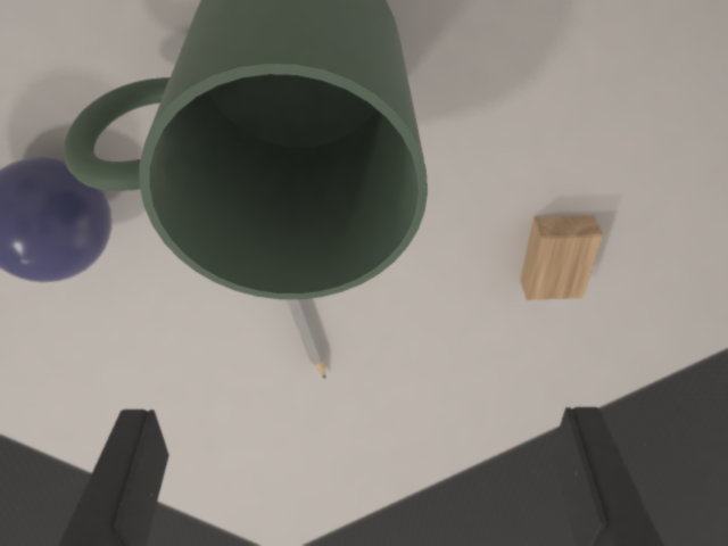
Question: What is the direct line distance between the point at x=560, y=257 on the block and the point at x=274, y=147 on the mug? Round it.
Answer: 16 cm.

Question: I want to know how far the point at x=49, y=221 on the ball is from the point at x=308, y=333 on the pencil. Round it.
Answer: 16 cm.

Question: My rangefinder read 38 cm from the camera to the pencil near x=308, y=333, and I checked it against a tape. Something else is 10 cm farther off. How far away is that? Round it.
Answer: 48 cm.

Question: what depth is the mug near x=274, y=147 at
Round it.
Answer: 30 cm.

